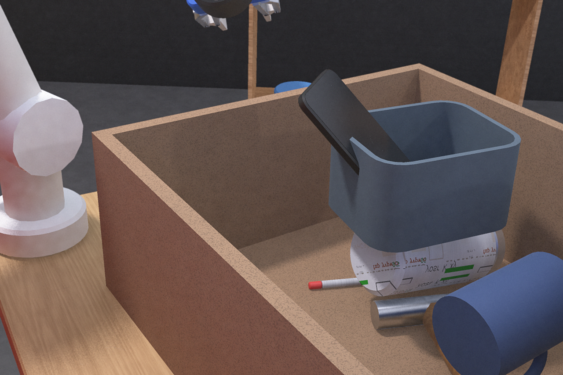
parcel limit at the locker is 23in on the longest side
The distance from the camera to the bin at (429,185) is 24in.
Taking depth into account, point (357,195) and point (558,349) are 9in apart.
